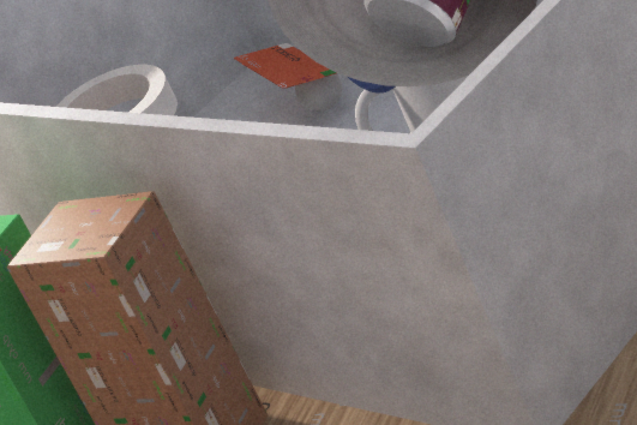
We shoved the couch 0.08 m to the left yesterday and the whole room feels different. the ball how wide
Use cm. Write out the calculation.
Distance: about 159.1 cm
Edge pixels: (300, 100), (340, 89)
Size in pixels = sqrt((340 - 300)^2 + (100 - 89)^2) = 41 px
Focal length: about 1890 px
Actual size = distance * size in pixels / focal length = 159.1 * 41 / 1890 = 3.5 cm
